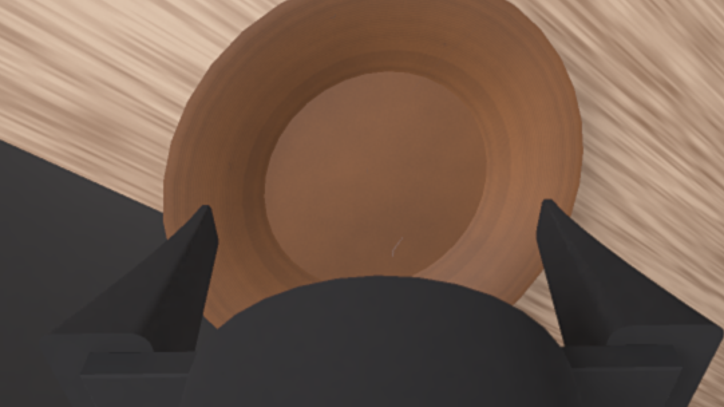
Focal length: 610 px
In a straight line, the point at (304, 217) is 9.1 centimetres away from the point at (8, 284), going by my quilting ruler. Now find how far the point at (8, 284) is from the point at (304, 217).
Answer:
9.1 centimetres.
